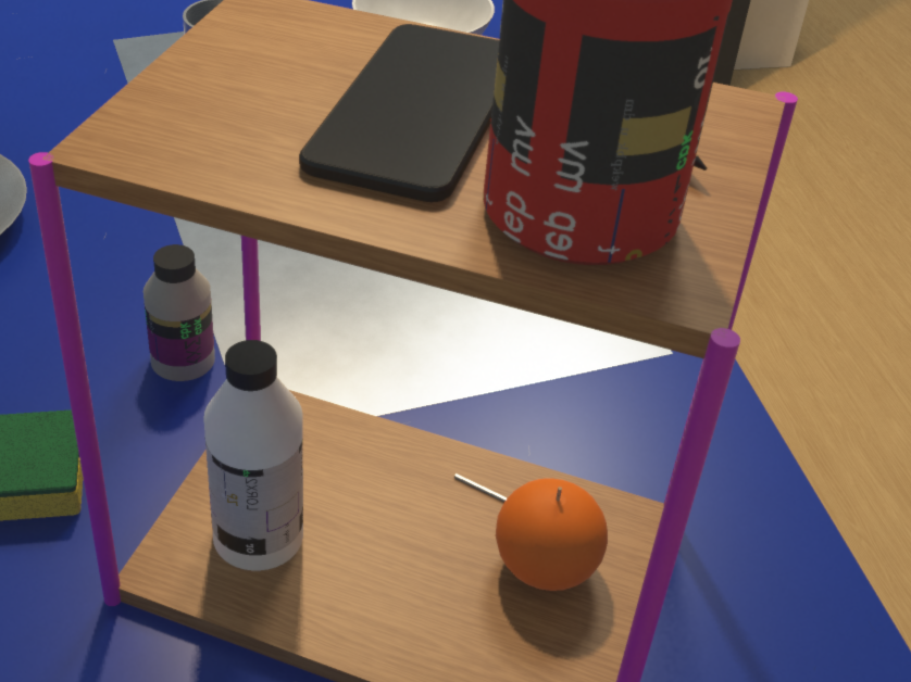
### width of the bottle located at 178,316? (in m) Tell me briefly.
I'd estimate 0.048 metres.

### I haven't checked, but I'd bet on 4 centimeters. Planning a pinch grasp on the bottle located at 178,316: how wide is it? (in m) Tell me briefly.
0.048 metres or so.

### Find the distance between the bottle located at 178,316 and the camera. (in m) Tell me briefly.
Somewhere near 0.884 metres.

